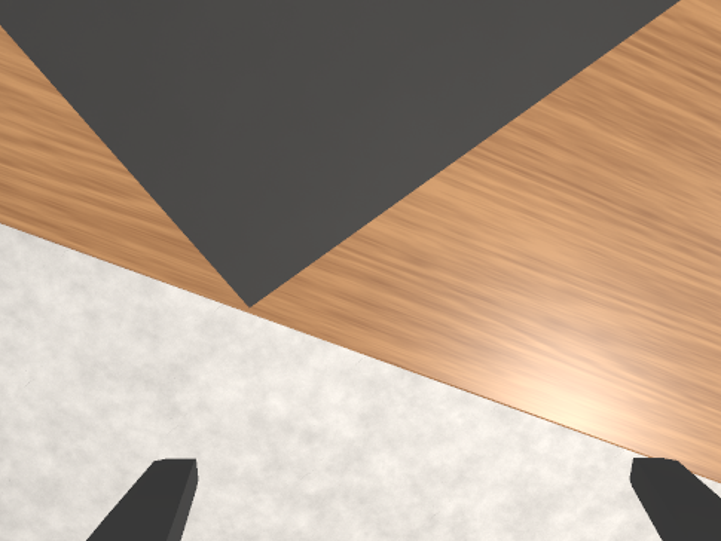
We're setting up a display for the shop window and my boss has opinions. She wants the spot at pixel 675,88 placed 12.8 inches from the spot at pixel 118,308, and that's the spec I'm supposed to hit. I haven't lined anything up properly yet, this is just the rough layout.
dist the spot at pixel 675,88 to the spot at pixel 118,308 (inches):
44.3
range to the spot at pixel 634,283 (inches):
13
